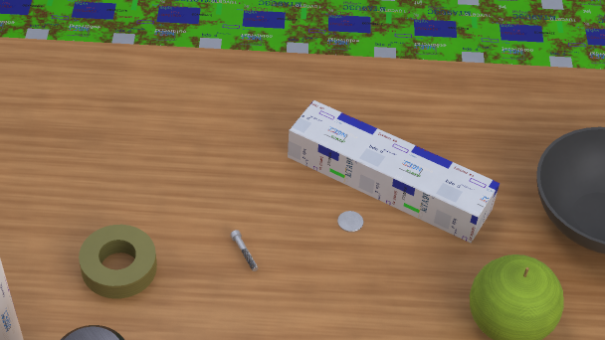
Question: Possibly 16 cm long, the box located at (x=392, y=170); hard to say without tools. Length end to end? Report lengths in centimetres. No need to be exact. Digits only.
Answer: 19

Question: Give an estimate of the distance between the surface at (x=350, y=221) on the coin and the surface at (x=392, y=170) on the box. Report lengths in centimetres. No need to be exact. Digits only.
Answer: 6

